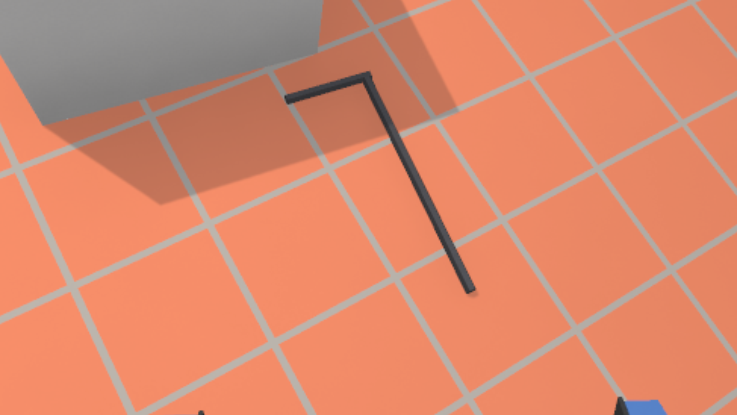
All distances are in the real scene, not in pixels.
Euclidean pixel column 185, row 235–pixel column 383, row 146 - 6.1cm
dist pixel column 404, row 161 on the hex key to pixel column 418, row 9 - 5.7cm
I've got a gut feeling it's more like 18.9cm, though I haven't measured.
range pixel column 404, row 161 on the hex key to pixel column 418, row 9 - 5.7cm
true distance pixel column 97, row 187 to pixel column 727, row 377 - 17.9cm
